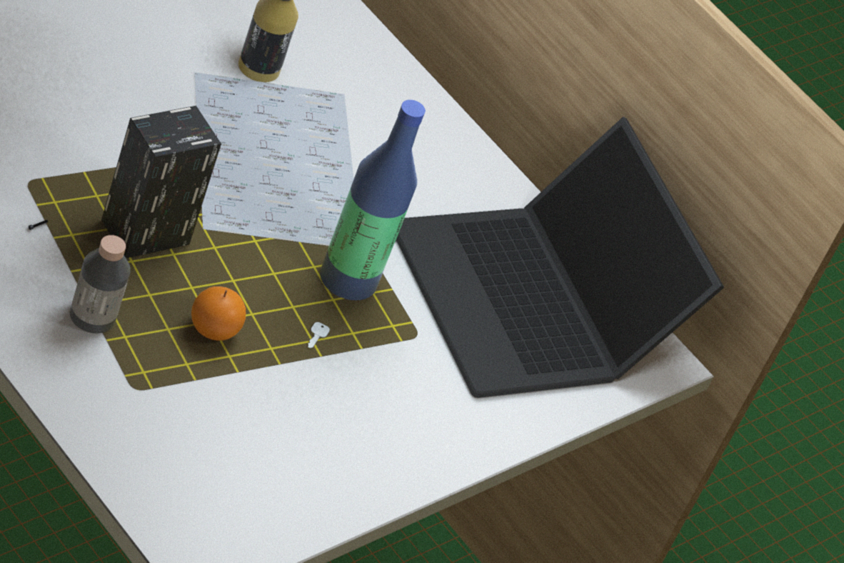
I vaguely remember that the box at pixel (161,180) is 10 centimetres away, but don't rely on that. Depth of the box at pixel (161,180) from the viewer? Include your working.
Real size ≈ 19.8 cm
Endpoints: (140, 254), (182, 107)
Size in pixels = √((182 − 140)² + (254 − 107)²) = 153 px
Focal length ≈ 2720 px
Distance = focal length × real size / size in pixels = 2720 × 19.8 / 153 = 352.0 cm
